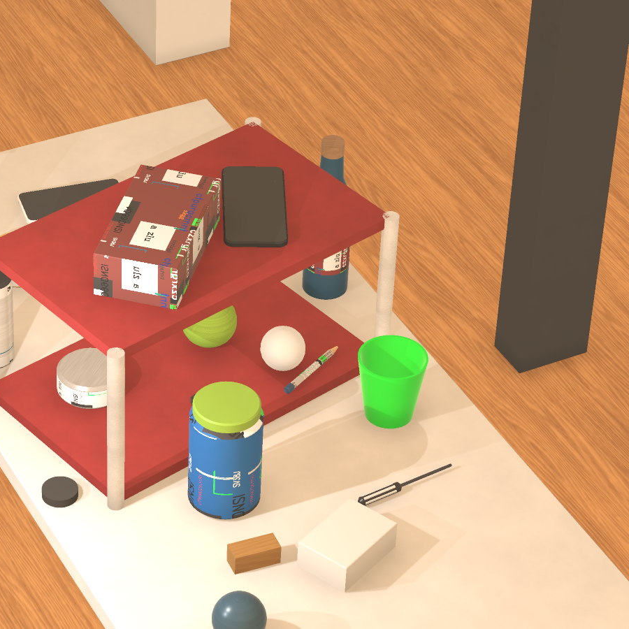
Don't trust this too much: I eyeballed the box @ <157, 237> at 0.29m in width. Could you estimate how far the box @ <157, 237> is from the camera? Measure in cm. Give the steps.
True size ≈ 11.4 cm
Endpoints: (114, 216), (201, 257)
Apparent size = √((201 - 114)² + (257 - 216)²) = 96 px
Focal length ≈ 2730 px
Depth = focal length × true size / apparent size = 2730 × 11.4 / 96 = 324.2 cm
